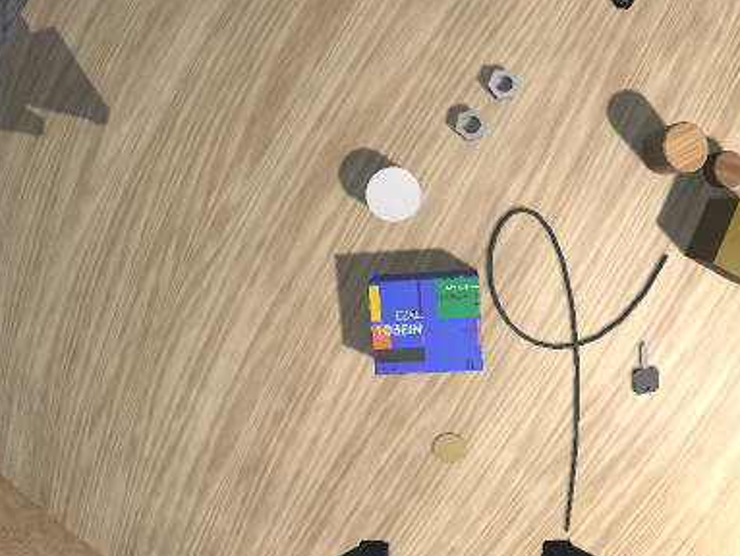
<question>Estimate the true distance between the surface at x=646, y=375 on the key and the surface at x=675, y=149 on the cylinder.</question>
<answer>About 17cm</answer>
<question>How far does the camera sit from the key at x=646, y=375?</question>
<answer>About 35.9cm</answer>
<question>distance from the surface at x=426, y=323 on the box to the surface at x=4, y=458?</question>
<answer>About 48.6cm</answer>
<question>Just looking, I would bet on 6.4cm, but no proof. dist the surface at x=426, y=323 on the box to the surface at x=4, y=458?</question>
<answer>About 48.6cm</answer>
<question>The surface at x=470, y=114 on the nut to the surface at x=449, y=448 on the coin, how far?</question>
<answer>About 24.5cm</answer>
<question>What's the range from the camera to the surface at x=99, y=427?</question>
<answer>About 44.1cm</answer>
